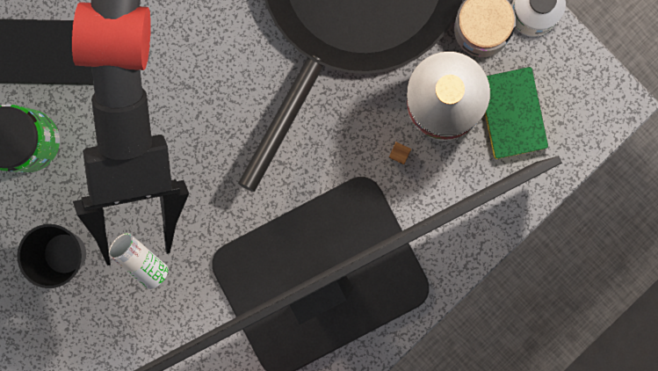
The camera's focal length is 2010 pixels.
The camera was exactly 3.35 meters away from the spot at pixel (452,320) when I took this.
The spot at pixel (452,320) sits 3.35 meters from the camera.
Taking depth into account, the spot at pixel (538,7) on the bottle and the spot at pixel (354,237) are 0.38 meters apart.
